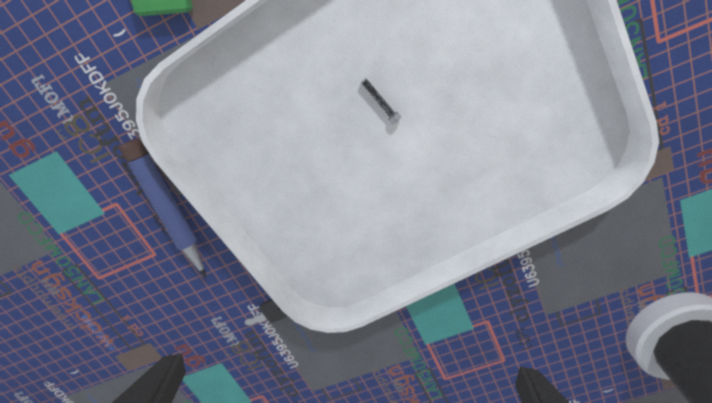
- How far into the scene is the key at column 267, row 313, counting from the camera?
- 41 centimeters
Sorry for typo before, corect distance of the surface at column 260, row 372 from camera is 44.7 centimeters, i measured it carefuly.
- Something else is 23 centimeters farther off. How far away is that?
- 67.7 centimeters
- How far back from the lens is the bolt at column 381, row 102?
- 31.9 centimeters
